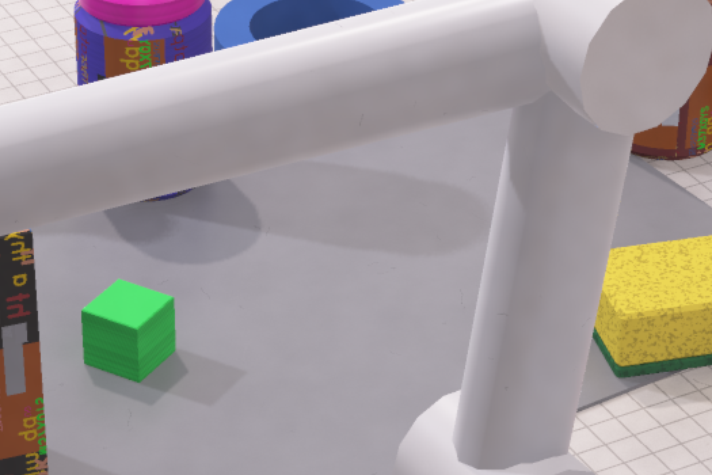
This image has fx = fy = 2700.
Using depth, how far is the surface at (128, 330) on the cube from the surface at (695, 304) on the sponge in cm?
26.3 cm
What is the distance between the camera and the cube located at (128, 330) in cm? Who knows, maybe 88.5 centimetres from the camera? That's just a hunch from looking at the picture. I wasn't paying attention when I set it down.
124.6 cm
